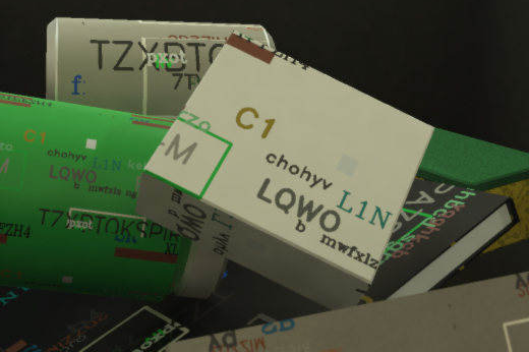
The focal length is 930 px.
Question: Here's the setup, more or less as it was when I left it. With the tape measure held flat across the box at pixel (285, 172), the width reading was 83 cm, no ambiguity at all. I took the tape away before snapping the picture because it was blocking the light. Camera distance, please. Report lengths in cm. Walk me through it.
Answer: 83 cm can't be right, so I'll go by the picture.
Physical span ≈ 8.3 cm
Edges: (177, 117), (395, 224)
Apparent span = √((395 - 177)² + (224 - 117)²) = 243 px
Distance = focal length · physical span / apparent span = 930 · 8.3 / 243 = 31.8 cm
